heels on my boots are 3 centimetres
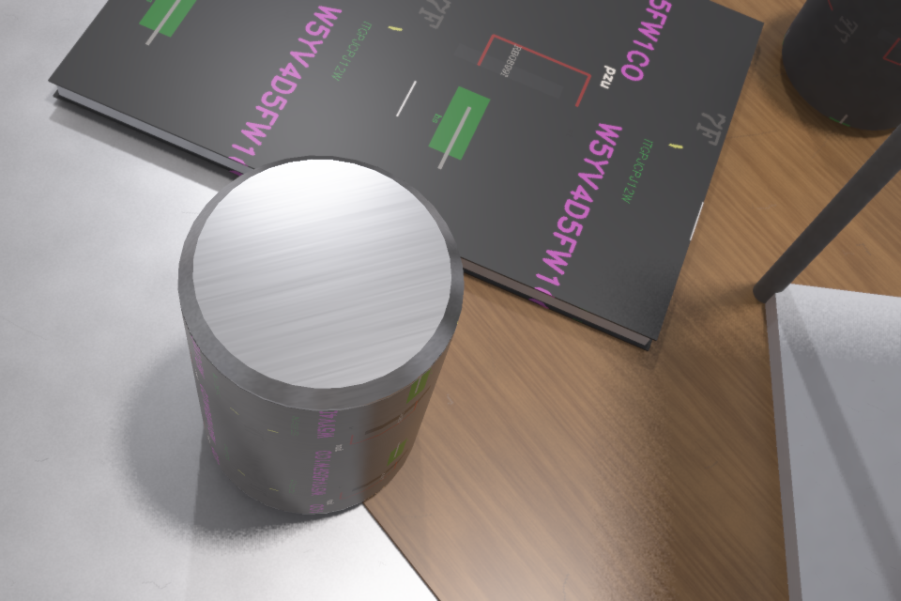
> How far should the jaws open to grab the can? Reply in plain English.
Just about 7.2 centimetres.
